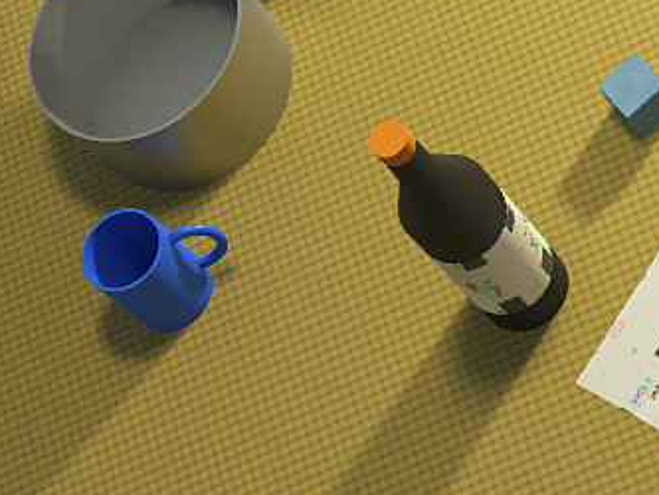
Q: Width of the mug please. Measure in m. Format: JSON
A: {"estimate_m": 0.11}
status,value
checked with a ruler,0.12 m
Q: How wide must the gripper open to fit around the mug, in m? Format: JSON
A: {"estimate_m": 0.12}
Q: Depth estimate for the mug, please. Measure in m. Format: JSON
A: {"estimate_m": 2.45}
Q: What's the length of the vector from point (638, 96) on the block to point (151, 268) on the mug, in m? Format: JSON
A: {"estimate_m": 0.45}
